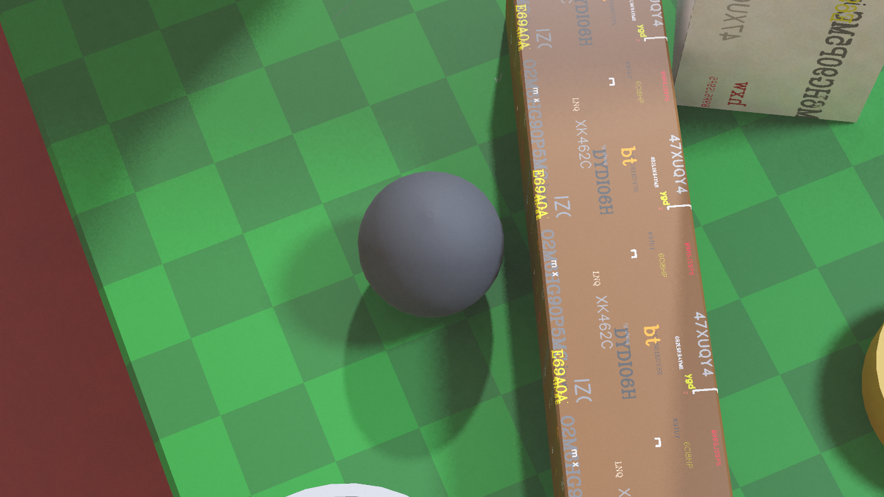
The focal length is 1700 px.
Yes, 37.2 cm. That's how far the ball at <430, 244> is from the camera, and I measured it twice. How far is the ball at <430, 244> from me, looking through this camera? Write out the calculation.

Distance = 37.2 cm (your figure)
Answer: 37.2 cm
